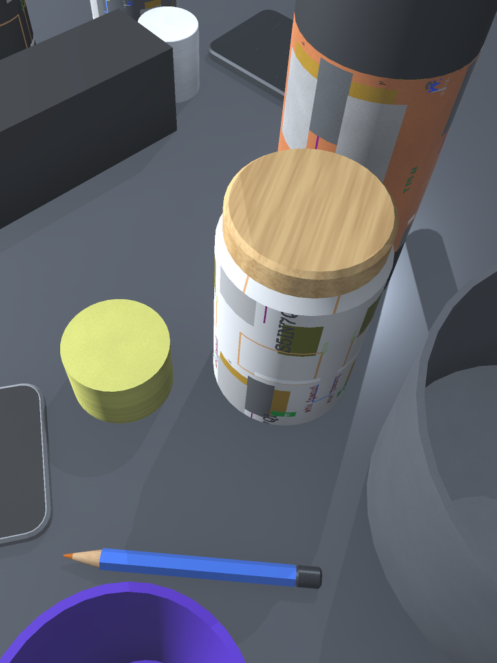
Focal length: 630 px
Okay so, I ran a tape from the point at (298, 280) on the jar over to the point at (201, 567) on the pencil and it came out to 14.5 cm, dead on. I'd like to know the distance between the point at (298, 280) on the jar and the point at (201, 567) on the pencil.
Straight line: 14.5 cm.
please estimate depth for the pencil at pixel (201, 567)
The camera is 29.1 cm from the pencil at pixel (201, 567).
